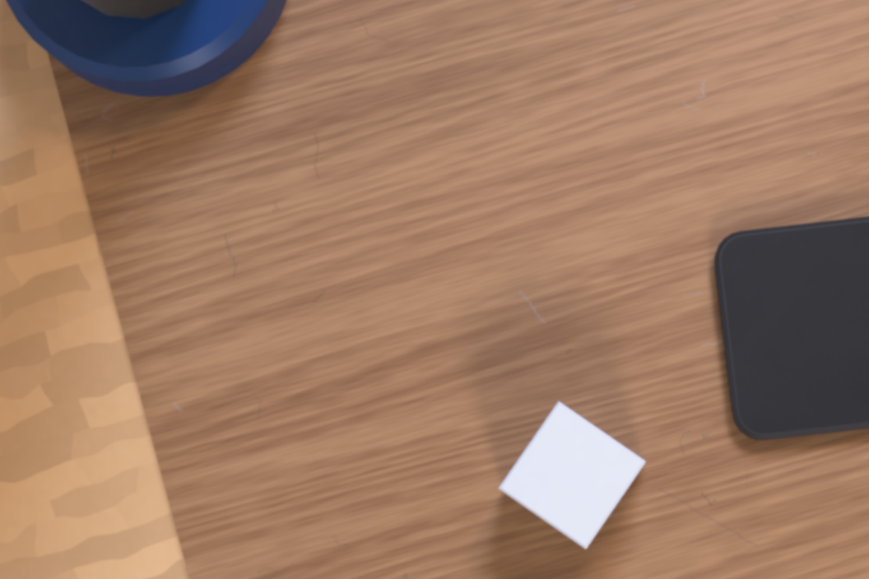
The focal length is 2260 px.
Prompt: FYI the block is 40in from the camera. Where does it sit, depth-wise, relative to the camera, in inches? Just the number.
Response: 40

